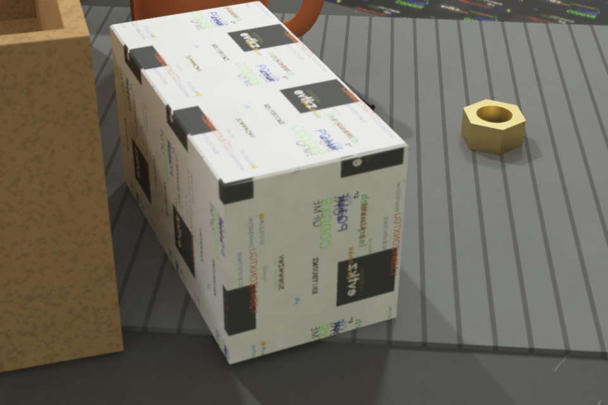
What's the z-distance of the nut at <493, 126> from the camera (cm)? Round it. around 49 cm
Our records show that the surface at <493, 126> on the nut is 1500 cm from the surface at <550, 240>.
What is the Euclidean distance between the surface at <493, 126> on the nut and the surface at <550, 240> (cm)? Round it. It looks closer to 7 cm, so I'd double-check that 1500 cm.
